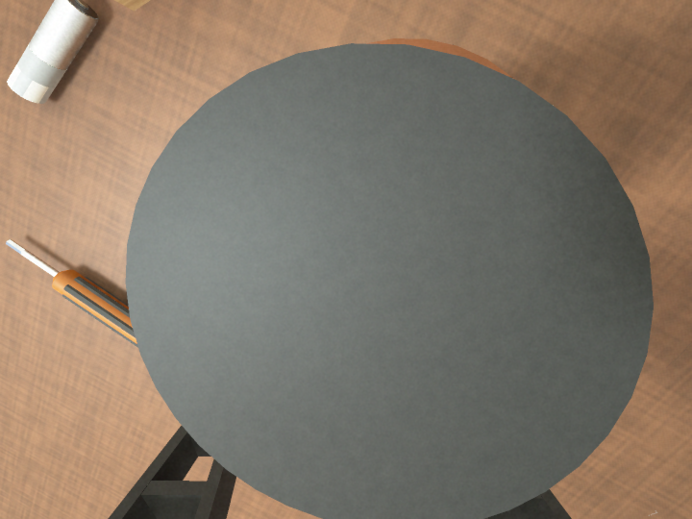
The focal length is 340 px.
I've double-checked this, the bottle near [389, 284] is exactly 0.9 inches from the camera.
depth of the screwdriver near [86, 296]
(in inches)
8.7
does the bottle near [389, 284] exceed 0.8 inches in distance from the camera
yep
